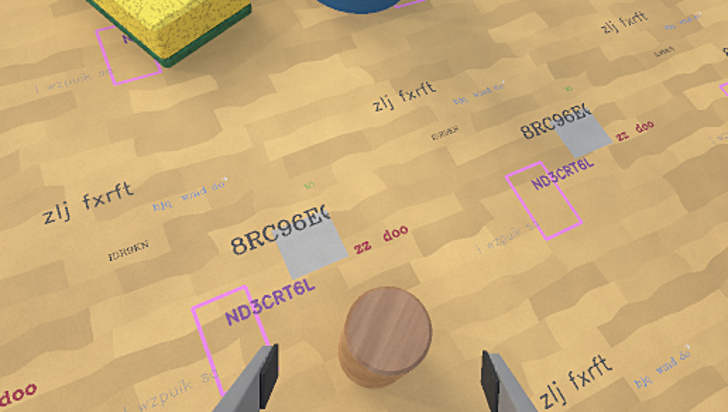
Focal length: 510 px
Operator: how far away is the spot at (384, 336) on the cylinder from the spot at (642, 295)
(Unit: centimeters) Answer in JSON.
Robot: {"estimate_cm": 13.5}
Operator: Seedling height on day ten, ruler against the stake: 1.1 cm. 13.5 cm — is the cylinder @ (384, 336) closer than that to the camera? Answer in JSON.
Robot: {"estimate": false}
